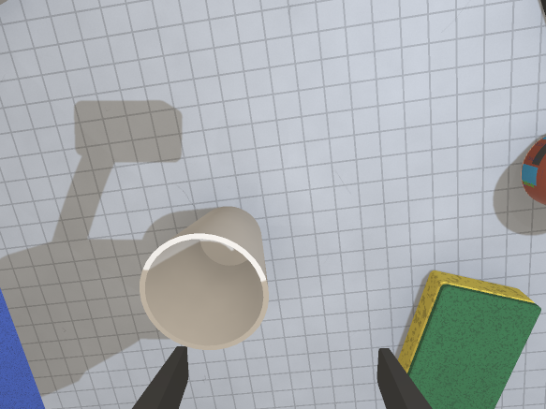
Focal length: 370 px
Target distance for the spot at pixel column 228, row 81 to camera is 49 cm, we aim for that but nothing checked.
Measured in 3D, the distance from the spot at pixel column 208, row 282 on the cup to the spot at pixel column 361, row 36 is 20 cm.
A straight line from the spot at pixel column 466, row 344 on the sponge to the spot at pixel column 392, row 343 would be 6 cm long.
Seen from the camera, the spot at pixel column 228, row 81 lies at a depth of 26 cm.
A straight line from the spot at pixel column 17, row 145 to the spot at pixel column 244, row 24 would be 19 cm long.
